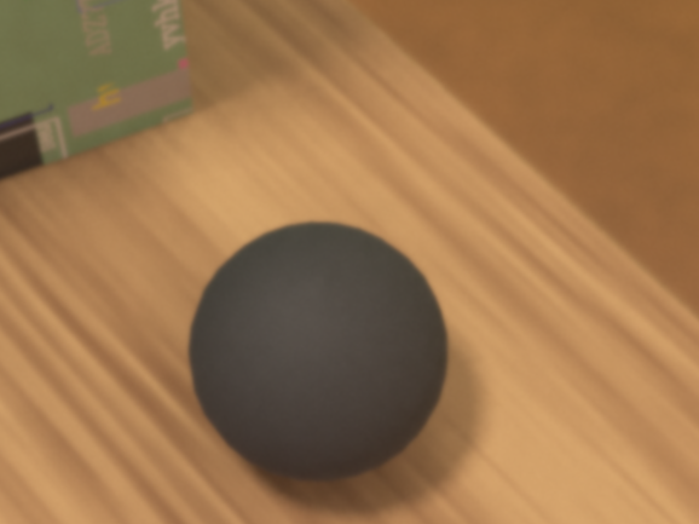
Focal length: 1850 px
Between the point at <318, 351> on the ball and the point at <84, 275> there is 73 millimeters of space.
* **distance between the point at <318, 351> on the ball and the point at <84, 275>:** 73 millimeters
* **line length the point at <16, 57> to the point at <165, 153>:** 42 millimeters
